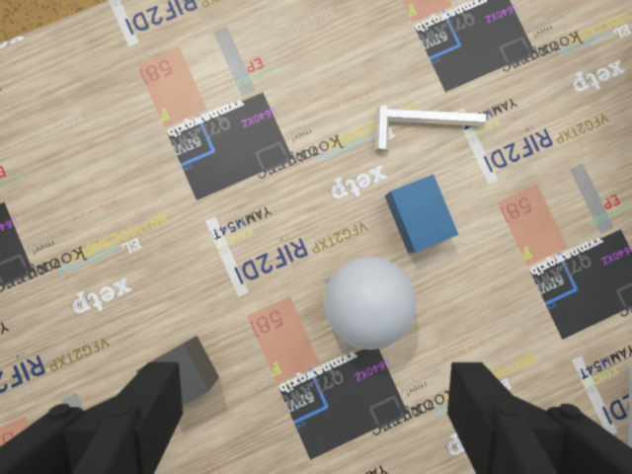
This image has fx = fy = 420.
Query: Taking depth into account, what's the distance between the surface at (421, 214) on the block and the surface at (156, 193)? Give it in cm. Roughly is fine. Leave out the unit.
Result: 19
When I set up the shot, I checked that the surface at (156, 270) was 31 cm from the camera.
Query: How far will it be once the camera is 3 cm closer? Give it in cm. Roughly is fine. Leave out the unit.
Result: 28
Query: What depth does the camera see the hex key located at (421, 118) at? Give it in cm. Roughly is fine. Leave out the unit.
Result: 31
